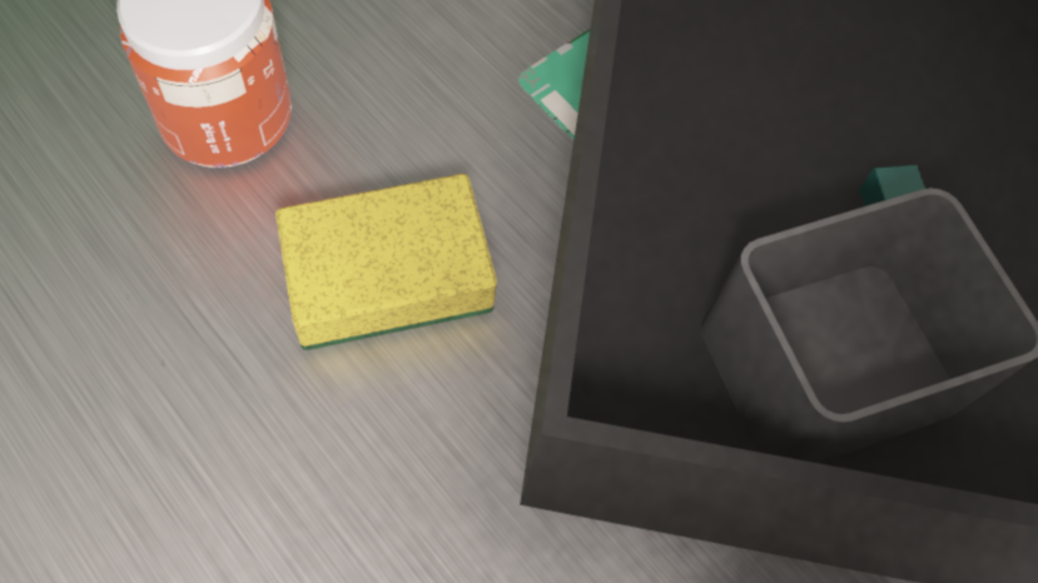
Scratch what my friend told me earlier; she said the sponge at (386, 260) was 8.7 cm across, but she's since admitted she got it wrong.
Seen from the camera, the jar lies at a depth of 50.6 cm.
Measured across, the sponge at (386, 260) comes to 10.1 cm.
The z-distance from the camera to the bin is 54.2 cm.
